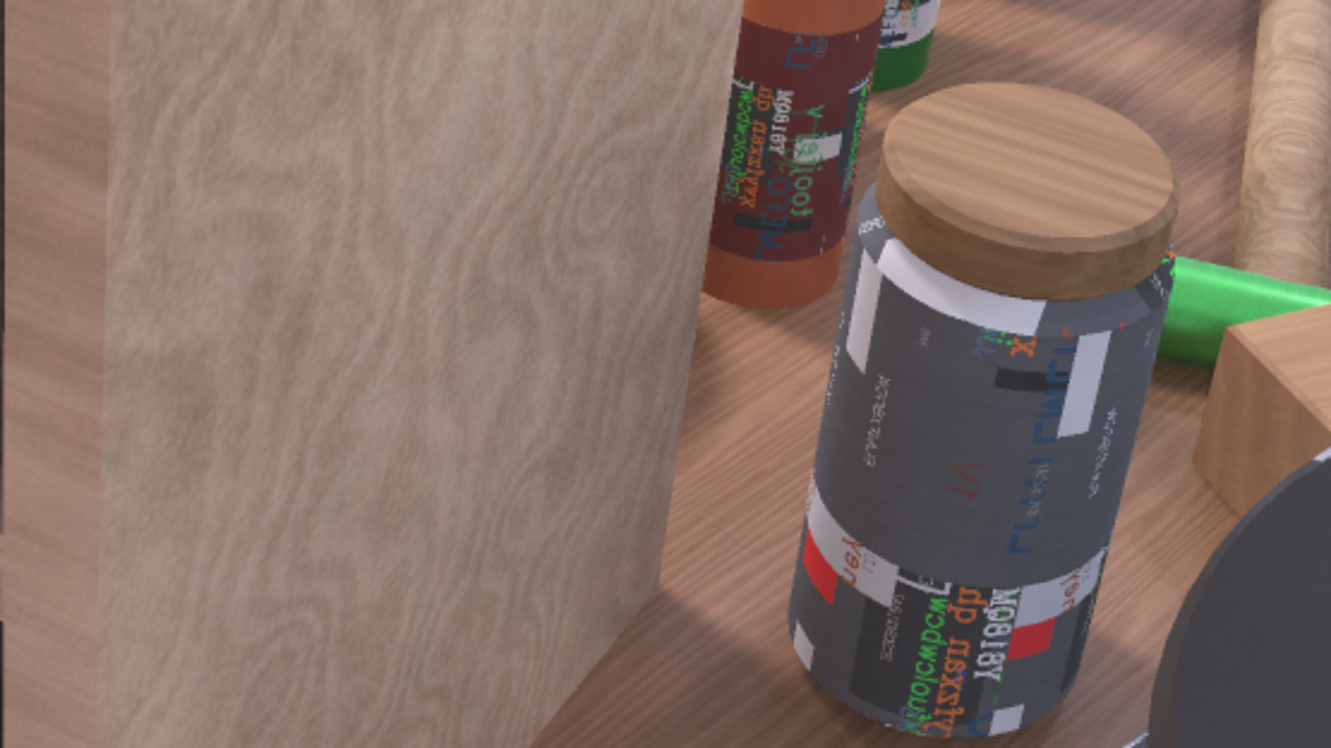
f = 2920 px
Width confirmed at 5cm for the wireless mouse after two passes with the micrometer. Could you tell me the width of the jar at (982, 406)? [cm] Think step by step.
Depth ≈ 58.9 cm
Opposite edges: (829, 383), (1133, 438)
Apparent span = √((1133 - 829)² + (438 - 383)²) = 309 px
Physical span = depth × apparent span / focal length = 58.9 × 309 / 2920 = 6.2 cm
